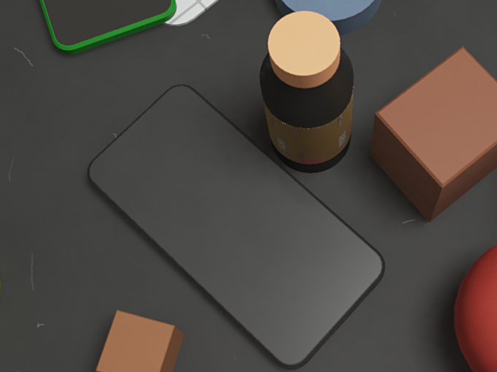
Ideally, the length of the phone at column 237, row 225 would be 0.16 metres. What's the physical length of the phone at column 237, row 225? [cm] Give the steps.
Depth ≈ 45.1 cm
Edge pixels: (133, 121), (343, 322)
Size in the image = √((343 − 133)² + (322 − 121)²) = 291 px
Focal length ≈ 890 px
Physical size = depth × size in the image ÷ focal length = 45.1 × 291 ÷ 890 = 14.7 cm
